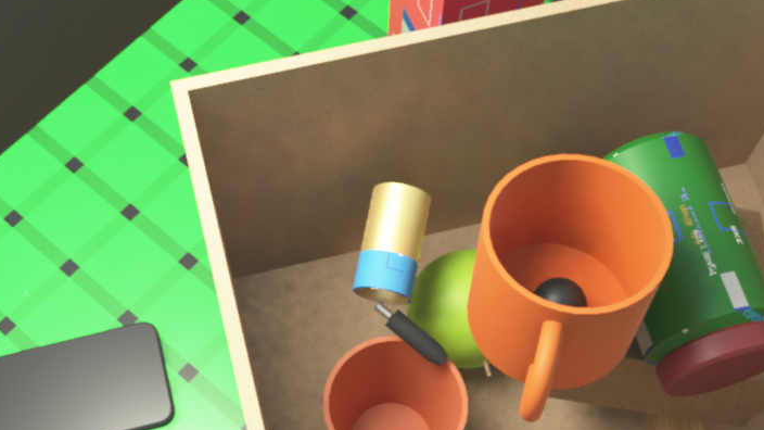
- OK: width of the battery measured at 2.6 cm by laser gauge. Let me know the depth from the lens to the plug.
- The camera is separated from the plug by 50 cm.
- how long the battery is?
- The overall length of the battery works out to 5.4 cm.
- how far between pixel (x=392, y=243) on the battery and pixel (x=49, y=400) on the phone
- In the real scene, pixel (x=392, y=243) on the battery and pixel (x=49, y=400) on the phone are separated by 20.7 cm, point to point.
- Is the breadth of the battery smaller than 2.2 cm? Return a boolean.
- false
